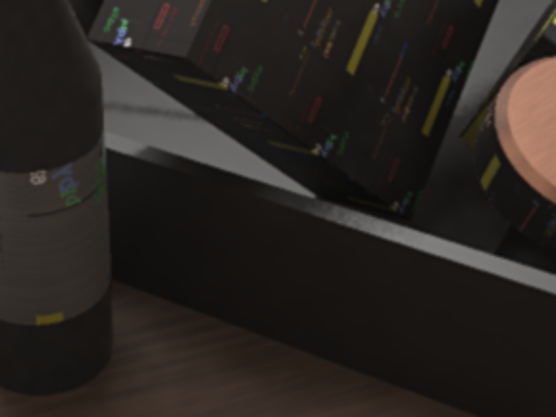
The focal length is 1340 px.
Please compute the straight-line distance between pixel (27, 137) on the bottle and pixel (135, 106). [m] 0.251 meters
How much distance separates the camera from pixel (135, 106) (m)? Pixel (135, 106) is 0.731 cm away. 0.731 cm can't be right. It looks like about 0.731 meters.
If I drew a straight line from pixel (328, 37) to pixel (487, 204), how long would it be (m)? 0.153 meters
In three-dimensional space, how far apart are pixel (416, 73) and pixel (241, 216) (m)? 0.115 meters
